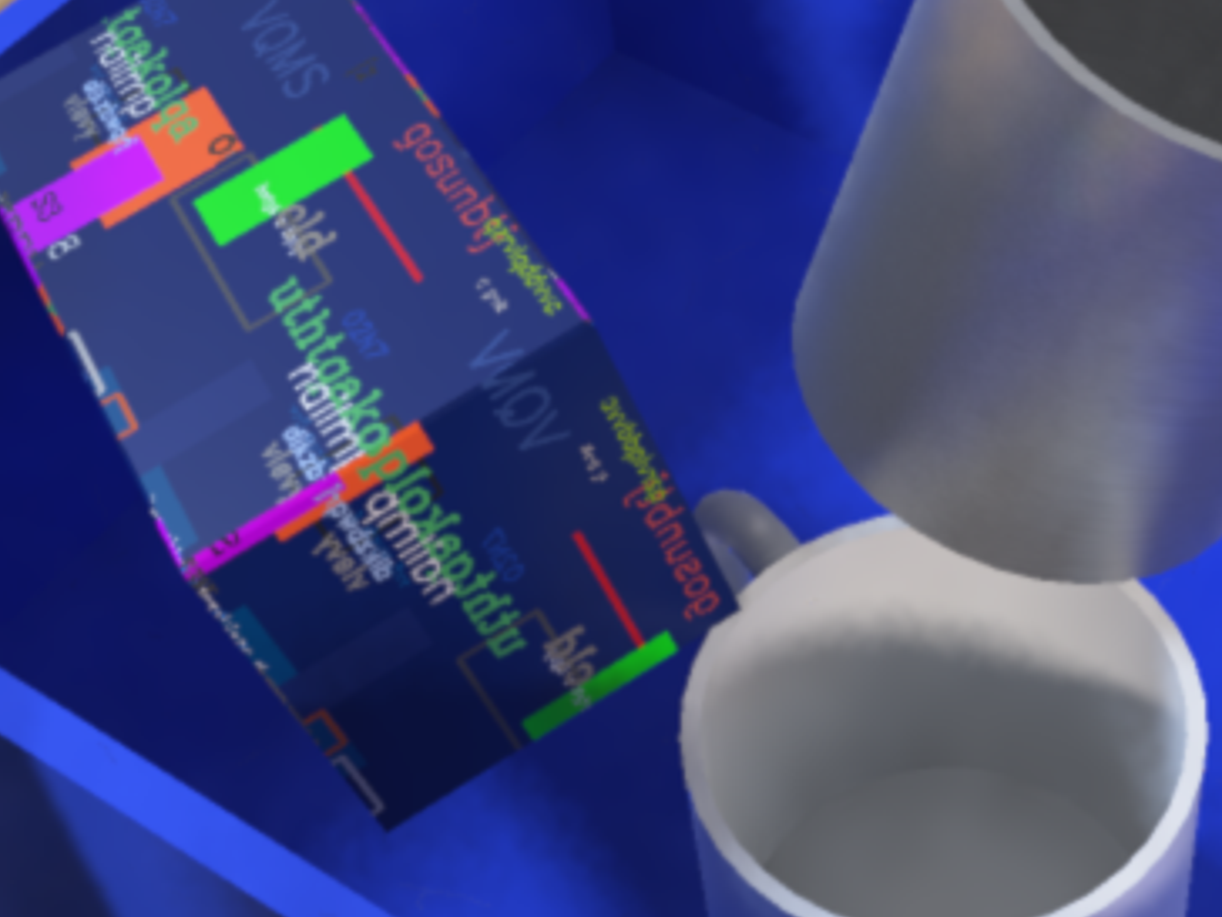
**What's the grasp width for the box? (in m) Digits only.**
0.07

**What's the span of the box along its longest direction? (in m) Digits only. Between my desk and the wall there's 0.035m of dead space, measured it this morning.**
0.14

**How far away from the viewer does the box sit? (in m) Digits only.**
0.38

